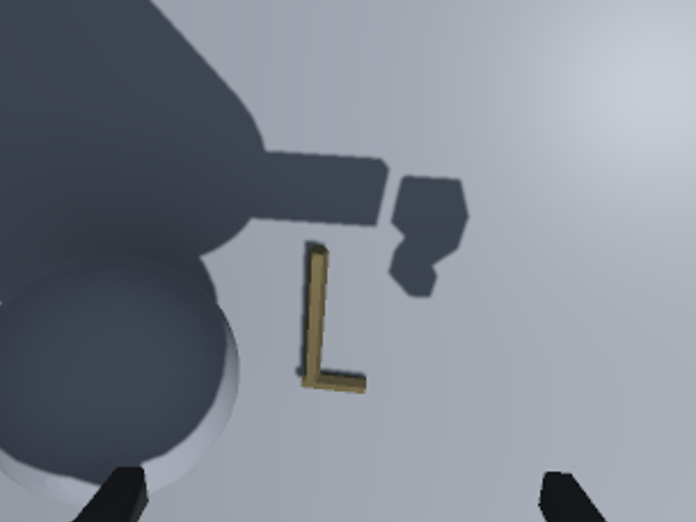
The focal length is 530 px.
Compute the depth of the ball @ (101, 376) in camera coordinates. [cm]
11.6 cm
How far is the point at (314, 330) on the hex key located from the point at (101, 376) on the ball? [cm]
6.9 cm
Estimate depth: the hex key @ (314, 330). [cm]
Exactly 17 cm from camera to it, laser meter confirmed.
17 cm
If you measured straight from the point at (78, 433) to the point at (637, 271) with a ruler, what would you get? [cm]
15.3 cm
